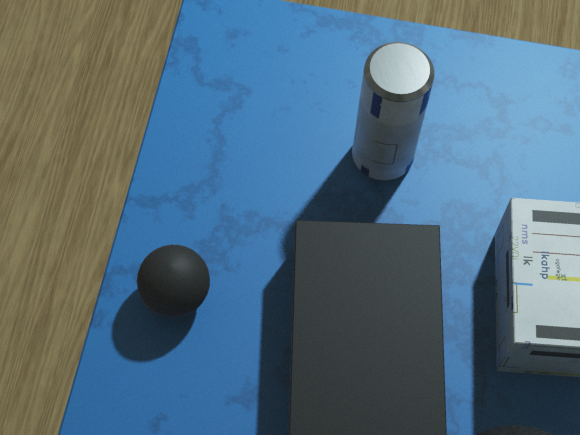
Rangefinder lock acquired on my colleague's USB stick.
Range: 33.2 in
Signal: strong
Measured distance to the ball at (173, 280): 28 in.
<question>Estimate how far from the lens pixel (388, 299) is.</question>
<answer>Roughly 27.9 in.</answer>
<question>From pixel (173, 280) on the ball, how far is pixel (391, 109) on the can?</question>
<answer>Roughly 7.1 in.</answer>
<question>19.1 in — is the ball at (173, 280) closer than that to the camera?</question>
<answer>No.</answer>
